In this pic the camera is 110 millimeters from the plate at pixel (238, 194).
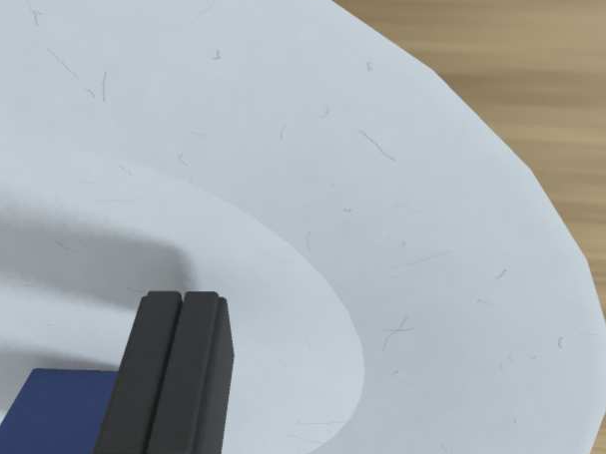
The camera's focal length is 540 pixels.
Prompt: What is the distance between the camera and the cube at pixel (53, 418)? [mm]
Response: 150 mm from the camera.

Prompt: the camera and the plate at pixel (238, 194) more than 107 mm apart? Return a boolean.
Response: True

